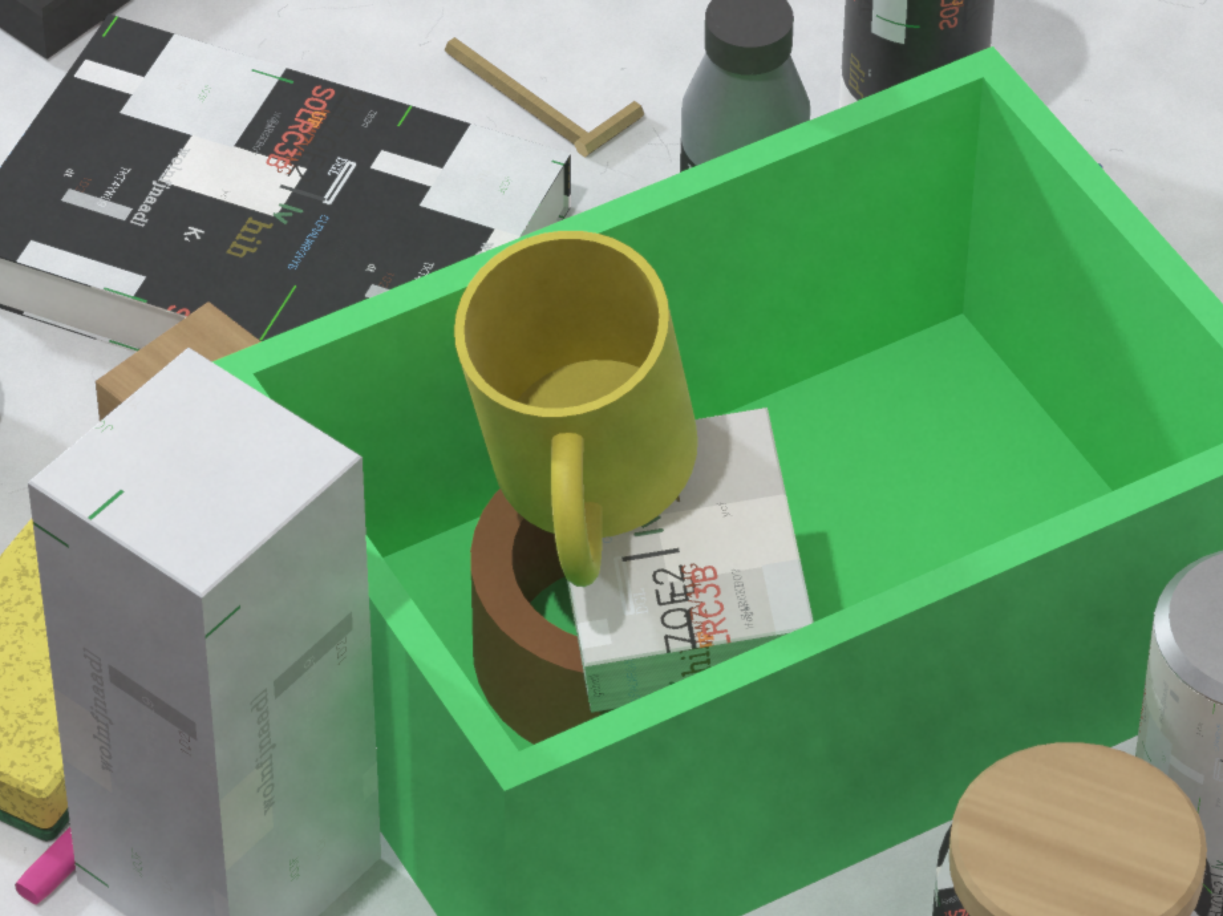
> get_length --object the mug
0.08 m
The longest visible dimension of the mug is 0.08 m.
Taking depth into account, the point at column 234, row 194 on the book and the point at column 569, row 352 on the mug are 0.16 m apart.
